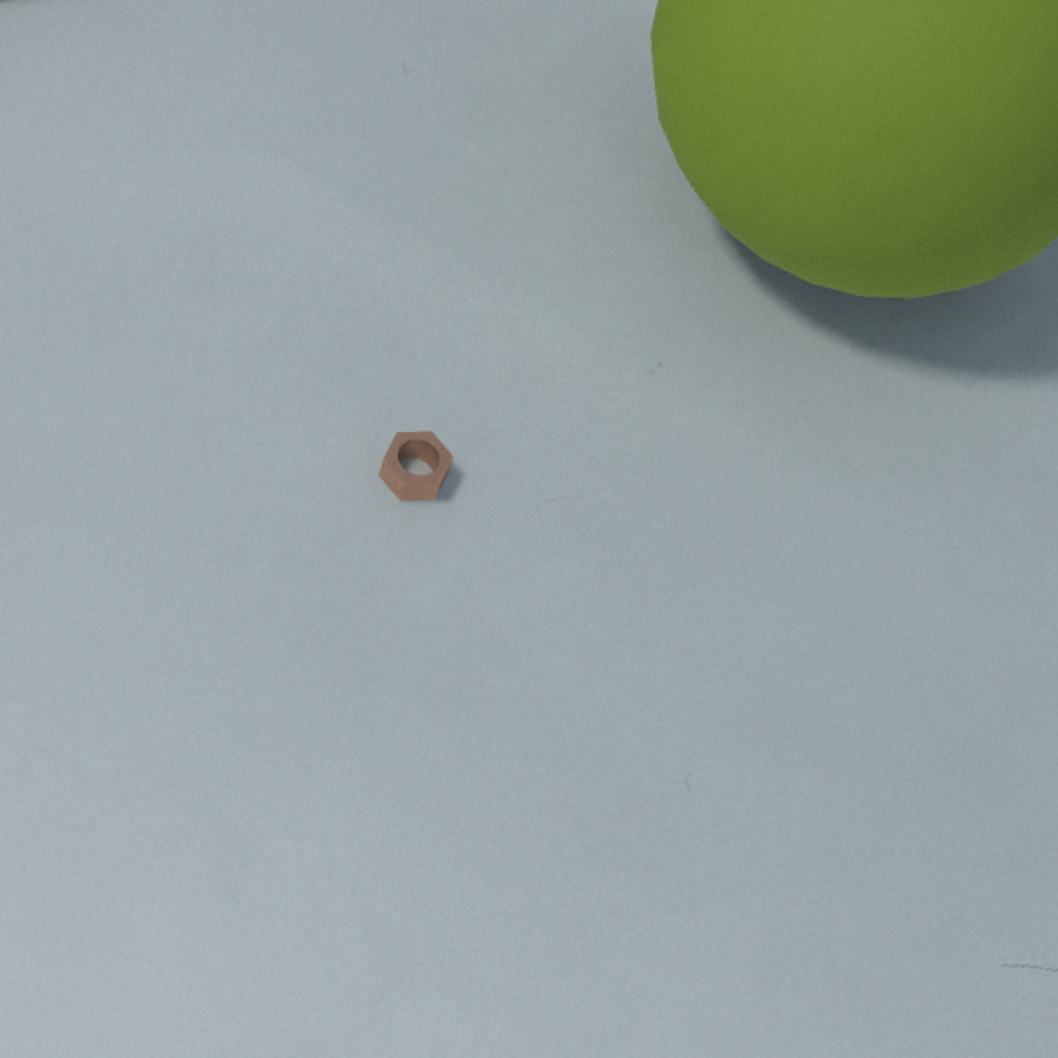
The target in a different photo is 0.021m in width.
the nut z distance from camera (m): 0.979
